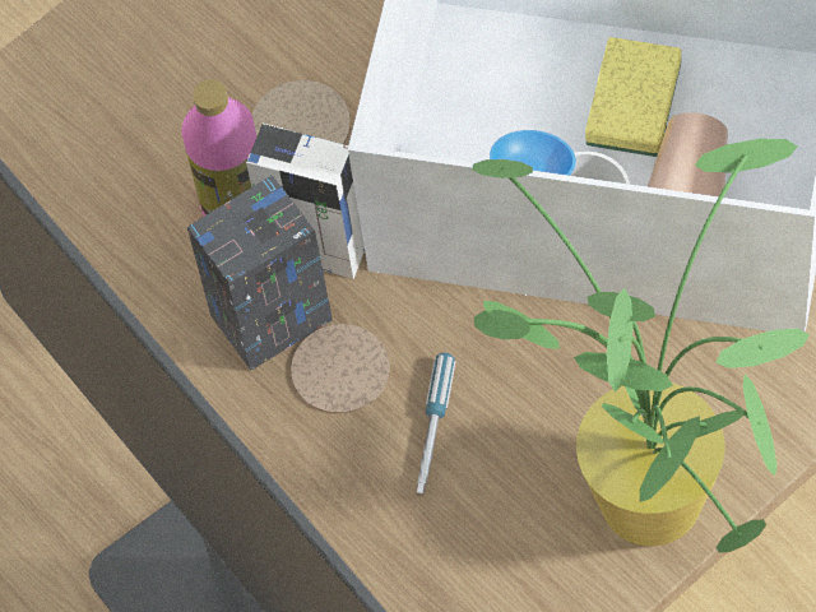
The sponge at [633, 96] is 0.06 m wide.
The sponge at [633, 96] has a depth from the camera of 2.5 m.
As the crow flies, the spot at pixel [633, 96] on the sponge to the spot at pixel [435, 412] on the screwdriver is 0.31 m.
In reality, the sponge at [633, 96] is 0.06 m wide.
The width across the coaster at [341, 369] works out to 0.07 m.
